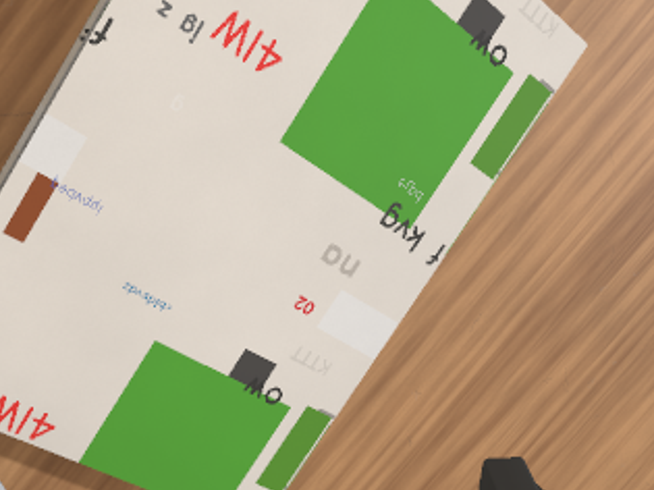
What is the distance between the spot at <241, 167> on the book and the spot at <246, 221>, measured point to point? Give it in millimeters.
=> 15 mm
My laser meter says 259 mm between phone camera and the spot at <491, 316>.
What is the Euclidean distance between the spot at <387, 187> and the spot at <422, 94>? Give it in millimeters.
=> 25 mm
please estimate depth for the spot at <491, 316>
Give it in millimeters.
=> 259 mm
